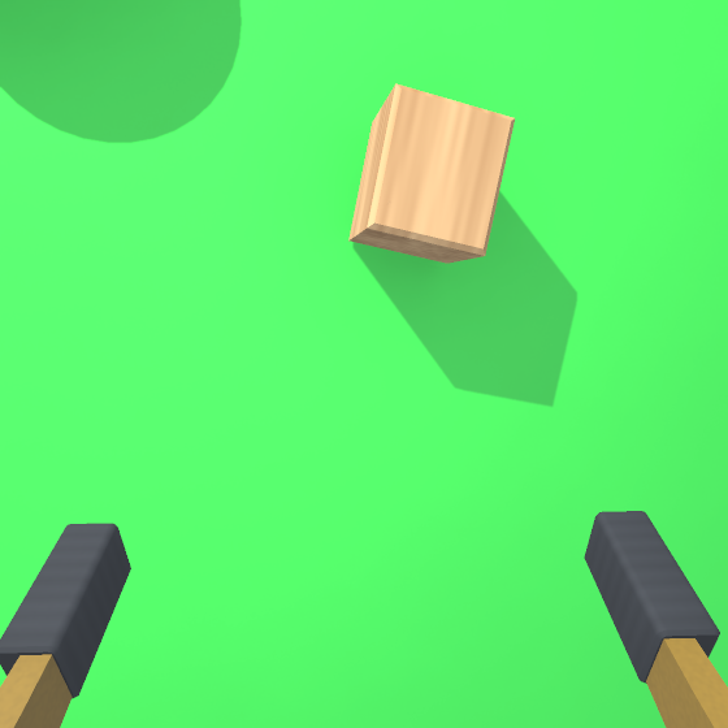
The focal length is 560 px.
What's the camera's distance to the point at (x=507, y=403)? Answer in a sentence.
I'd estimate 18 cm.
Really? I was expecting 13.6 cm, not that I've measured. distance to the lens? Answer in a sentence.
The depth is 18 cm.
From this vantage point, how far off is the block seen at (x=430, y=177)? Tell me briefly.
Approximately 13.5 cm.
